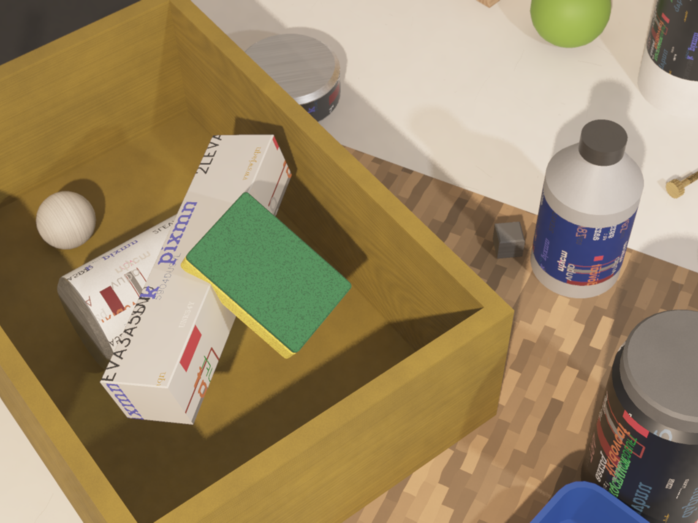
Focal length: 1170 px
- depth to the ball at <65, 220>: 84.5 cm.
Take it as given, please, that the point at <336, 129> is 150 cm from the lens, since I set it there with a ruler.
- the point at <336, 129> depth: 150 cm.
